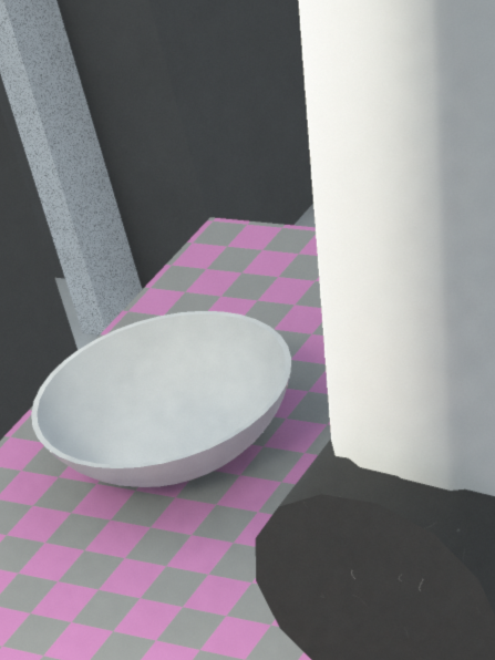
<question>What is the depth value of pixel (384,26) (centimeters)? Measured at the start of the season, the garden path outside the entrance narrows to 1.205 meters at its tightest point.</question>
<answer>67.1 cm</answer>
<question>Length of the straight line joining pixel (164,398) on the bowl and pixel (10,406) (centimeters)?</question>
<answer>28.4 cm</answer>
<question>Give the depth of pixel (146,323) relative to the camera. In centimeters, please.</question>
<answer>124.5 cm</answer>
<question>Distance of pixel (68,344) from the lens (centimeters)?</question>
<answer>154.7 cm</answer>
